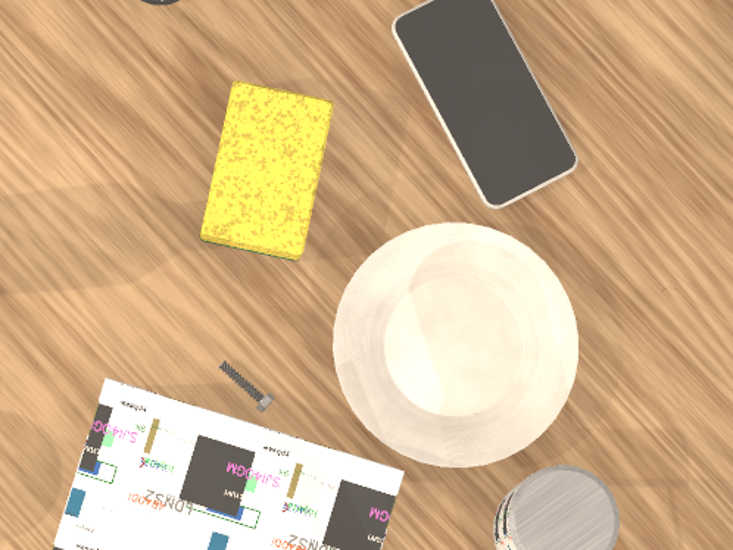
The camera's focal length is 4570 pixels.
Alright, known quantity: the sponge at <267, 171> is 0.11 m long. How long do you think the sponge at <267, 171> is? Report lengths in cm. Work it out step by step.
True span ≈ 11.0 cm (your figure)
So the length is 11.0 cm.
